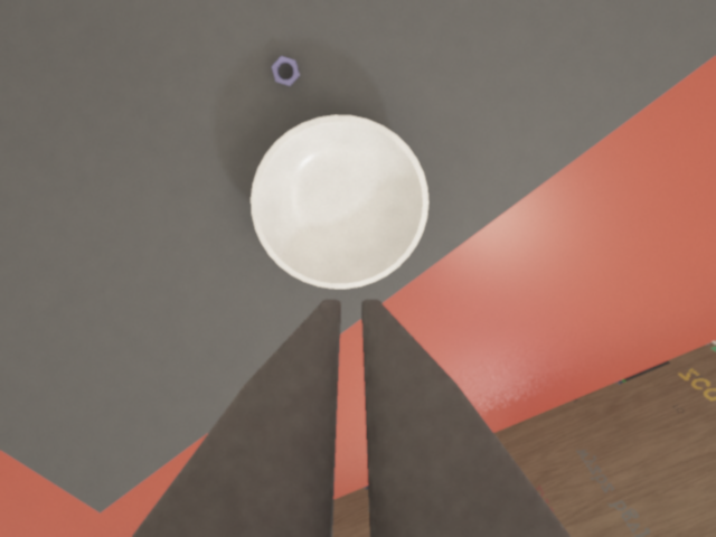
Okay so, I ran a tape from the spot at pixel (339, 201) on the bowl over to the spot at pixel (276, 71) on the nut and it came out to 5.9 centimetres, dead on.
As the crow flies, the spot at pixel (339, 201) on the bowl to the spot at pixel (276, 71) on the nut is 5.9 centimetres.
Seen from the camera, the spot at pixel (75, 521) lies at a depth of 26.8 centimetres.
